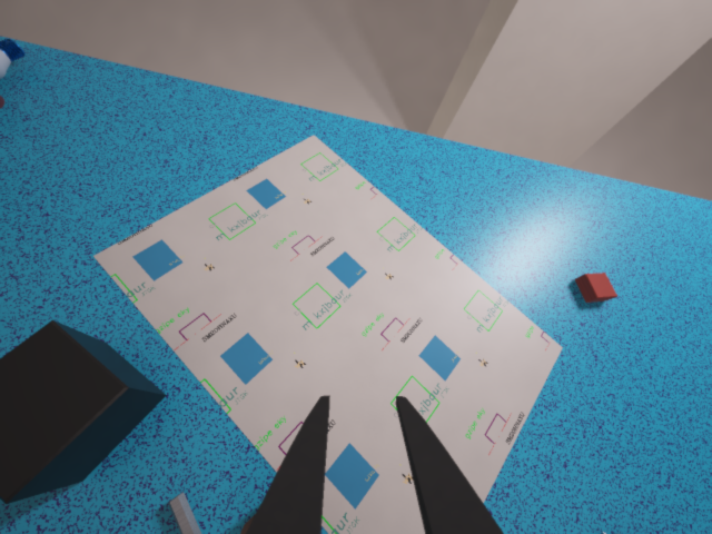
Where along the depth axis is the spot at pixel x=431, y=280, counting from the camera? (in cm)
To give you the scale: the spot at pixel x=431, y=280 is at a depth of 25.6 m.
I think there's been a mix-up: it looks like 25.6cm, not 25.6 m.
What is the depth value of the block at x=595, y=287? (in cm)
27.1cm
